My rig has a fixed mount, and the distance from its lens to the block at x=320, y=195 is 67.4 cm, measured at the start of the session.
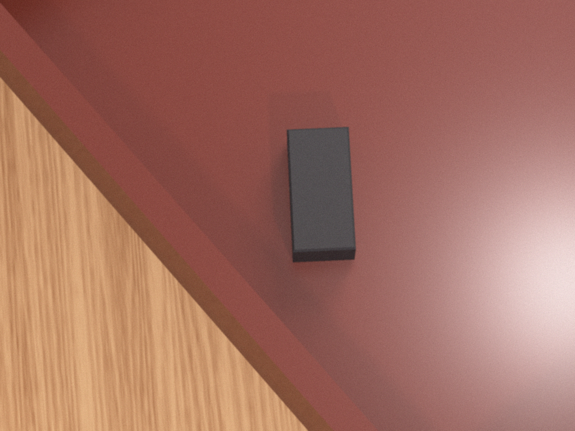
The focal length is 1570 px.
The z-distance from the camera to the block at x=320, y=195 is 67.4 cm.
